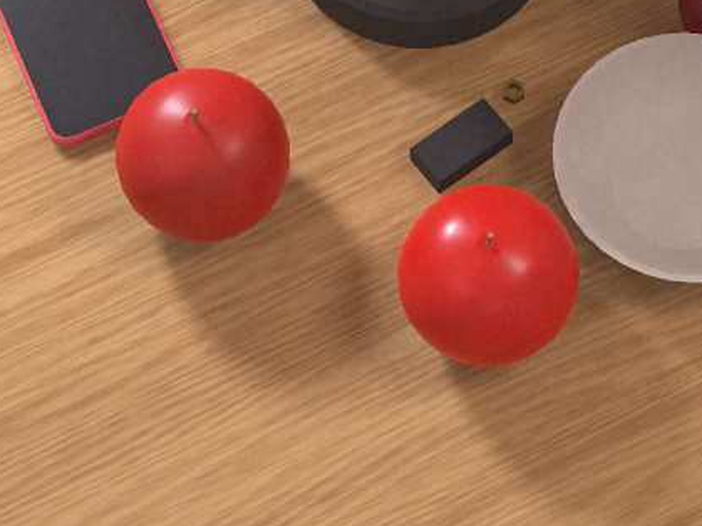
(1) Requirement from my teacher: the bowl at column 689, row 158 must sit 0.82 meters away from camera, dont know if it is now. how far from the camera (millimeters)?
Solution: 1152 mm
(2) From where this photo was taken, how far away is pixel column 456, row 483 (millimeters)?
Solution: 1103 mm
